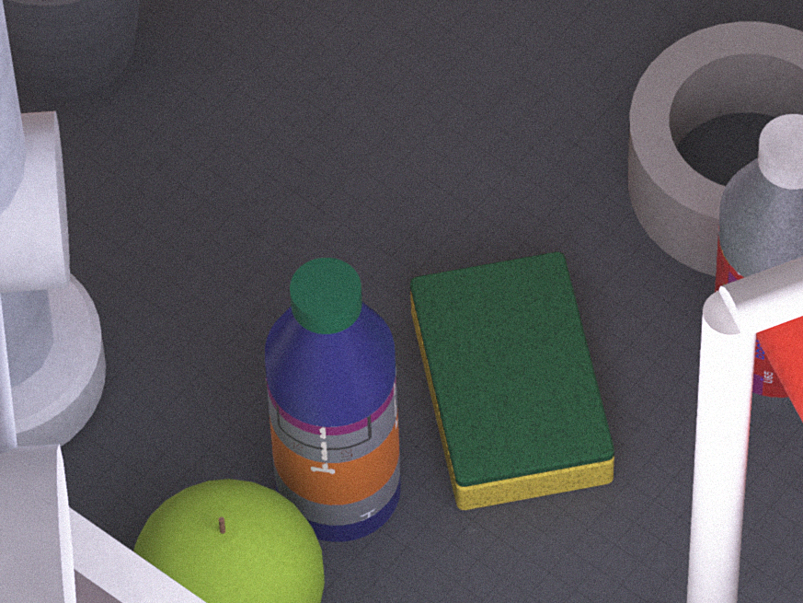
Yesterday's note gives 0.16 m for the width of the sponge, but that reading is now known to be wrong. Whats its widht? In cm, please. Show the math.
Depth ≈ 224.3 cm
Opposite edges: (431, 399), (590, 361)
Size in the image = √((590 - 431)² + (399 - 361)²) = 163 px
Focal length ≈ 5000 px
Real size = depth × size in the image / focal length = 224.3 × 163 / 5000 = 7.3 cm
